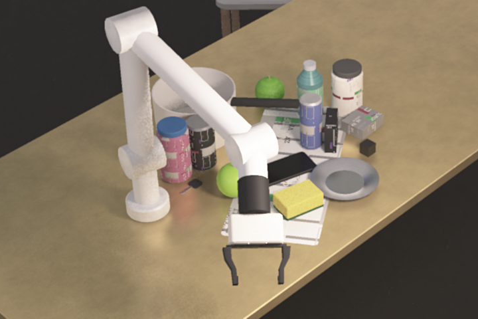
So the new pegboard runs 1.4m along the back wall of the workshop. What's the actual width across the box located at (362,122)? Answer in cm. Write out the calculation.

Depth ~ 289.9 cm
Edges: (348, 133), (376, 111)
Span in the image = sqrt((376 - 348)**2 + (133 - 111)**2) = 36 px
Focal length ~ 1210 px
Real span = depth * span in the image / focal length = 289.9 * 36 / 1210 = 8.6 cm
